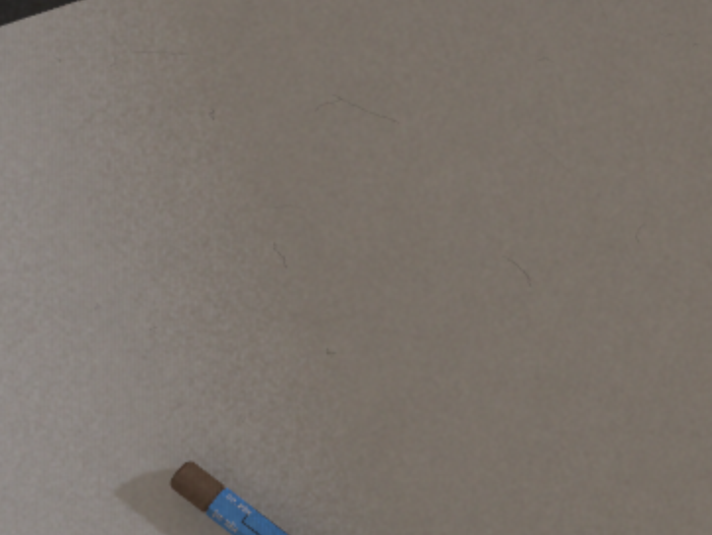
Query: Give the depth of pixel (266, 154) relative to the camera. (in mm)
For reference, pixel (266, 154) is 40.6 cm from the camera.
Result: 406 mm.
